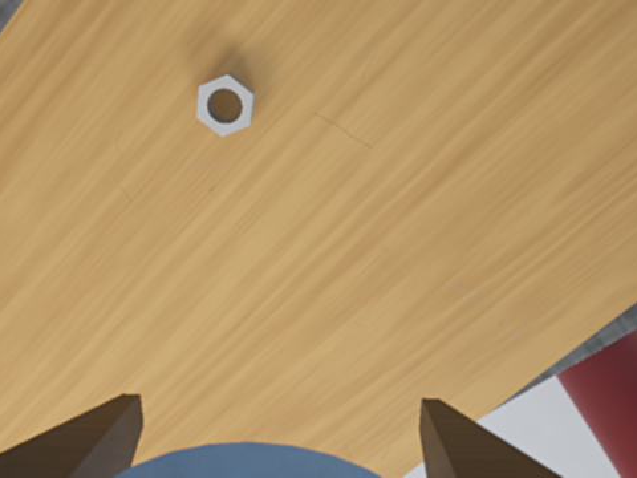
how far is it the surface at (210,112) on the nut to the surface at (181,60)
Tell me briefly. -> Close to 2.2 centimeters.
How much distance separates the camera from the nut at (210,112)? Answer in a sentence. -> The depth is 21.2 centimeters.
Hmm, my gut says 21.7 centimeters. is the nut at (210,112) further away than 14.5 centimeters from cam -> Yes
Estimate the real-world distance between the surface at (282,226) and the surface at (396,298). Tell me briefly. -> Roughly 5.8 centimeters.
